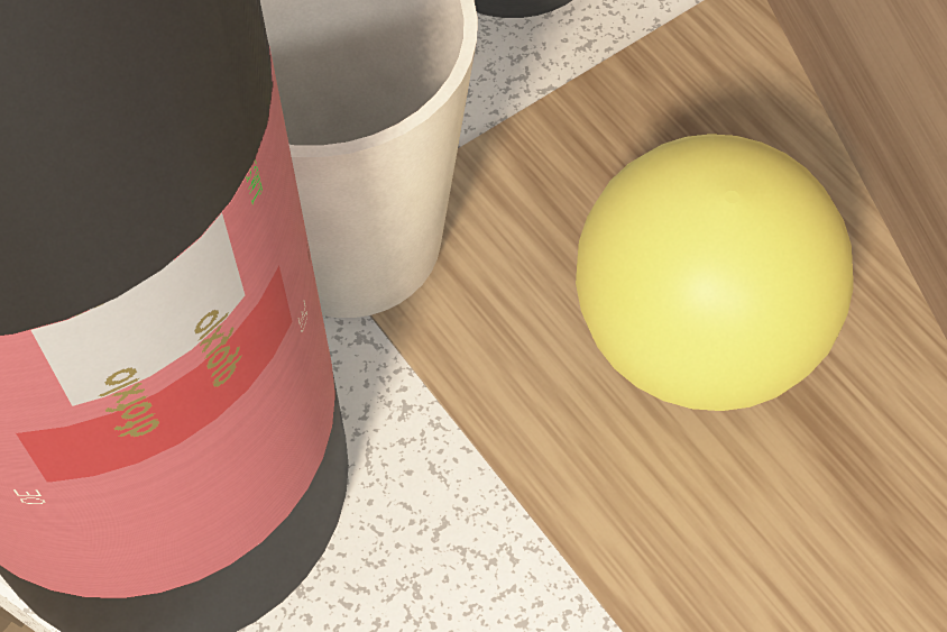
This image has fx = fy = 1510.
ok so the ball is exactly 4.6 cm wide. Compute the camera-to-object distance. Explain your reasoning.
True size ~ 4.6 cm (from the question)
Endpoints: (596, 342), (832, 204)
Size in the image = sqrt((832 - 596)**2 + (342 - 204)**2) = 273 px
Distance from the camera = focal length * true size / size in the image = 1510 * 4.6 / 273 = 25.4 cm
